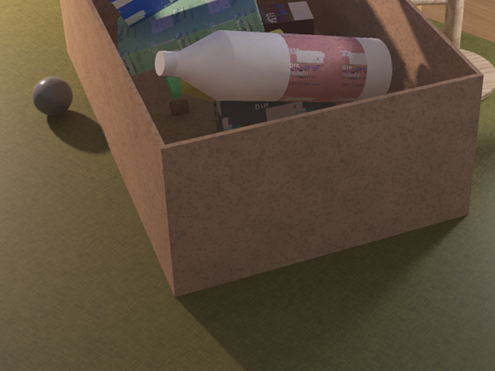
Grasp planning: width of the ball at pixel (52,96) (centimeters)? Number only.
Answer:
6
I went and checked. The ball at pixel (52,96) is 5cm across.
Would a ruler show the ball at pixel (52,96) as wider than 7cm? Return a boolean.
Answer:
false
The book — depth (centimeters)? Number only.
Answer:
135
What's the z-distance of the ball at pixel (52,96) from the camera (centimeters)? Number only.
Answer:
142
